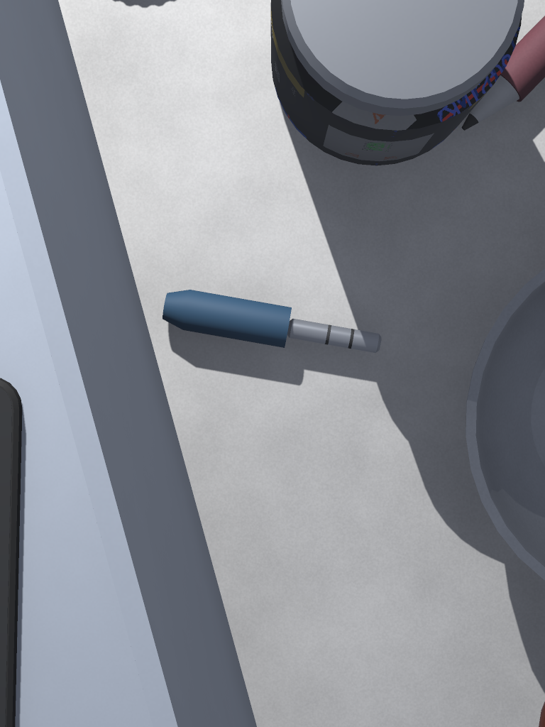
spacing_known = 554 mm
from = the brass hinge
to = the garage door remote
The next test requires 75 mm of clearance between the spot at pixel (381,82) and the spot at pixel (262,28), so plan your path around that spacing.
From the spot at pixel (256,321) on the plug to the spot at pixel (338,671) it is 118 mm.
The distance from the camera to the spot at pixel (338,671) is 432 mm.
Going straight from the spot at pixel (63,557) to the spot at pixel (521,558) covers 147 mm.
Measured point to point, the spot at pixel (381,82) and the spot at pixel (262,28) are 108 mm apart.
